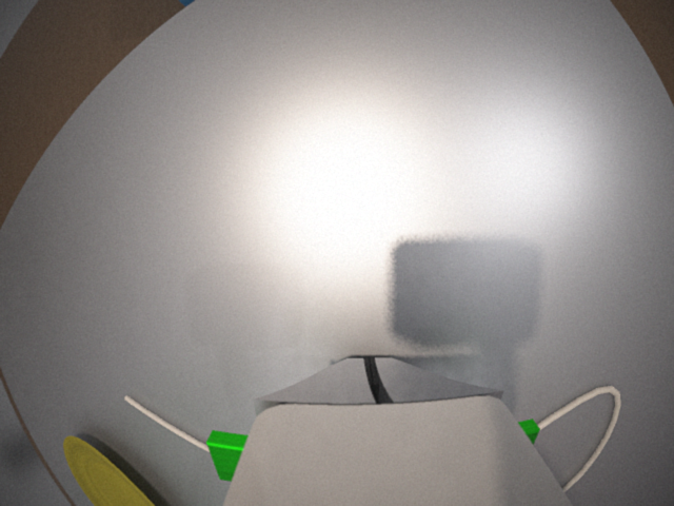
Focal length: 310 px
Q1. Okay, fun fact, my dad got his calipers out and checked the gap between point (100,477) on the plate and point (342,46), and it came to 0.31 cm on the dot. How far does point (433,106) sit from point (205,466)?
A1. around 22.1 cm

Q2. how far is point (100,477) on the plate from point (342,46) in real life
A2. 0.31 cm can't be right. It looks like about 37.4 cm.

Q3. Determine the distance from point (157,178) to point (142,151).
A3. around 2.1 cm

